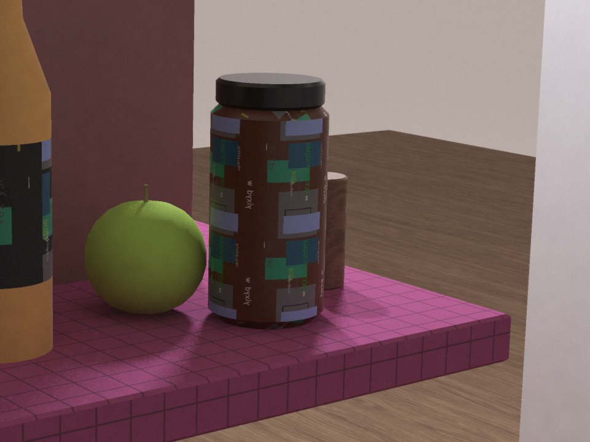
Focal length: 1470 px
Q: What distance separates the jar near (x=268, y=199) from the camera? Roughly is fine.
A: 0.82 metres
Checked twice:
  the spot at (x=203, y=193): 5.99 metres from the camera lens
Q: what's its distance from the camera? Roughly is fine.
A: 5.99 metres
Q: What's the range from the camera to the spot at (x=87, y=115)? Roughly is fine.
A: 1 metre
